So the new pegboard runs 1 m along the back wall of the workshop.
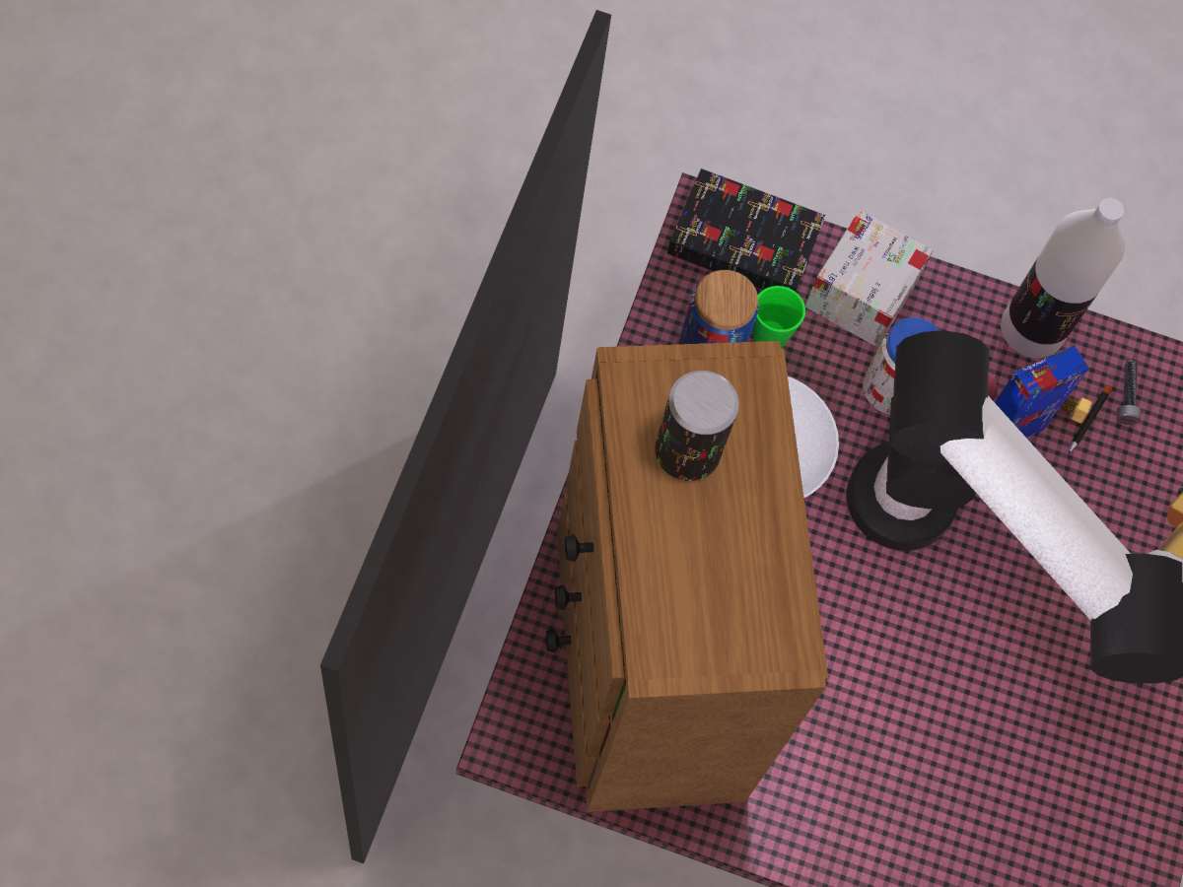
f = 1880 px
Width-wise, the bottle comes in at 0.08 m.
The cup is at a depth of 2.46 m.
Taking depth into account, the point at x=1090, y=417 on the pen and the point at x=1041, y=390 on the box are 0.22 m apart.
